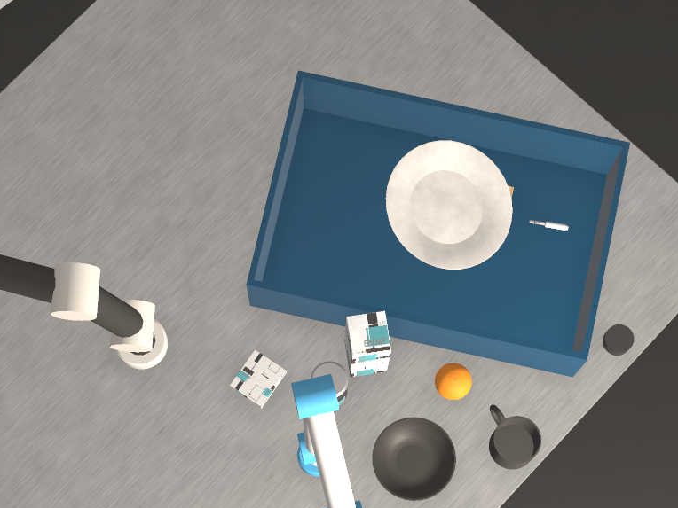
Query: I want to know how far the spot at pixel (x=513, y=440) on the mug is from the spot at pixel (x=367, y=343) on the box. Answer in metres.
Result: 0.36
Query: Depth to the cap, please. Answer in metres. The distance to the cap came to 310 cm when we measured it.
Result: 3.1
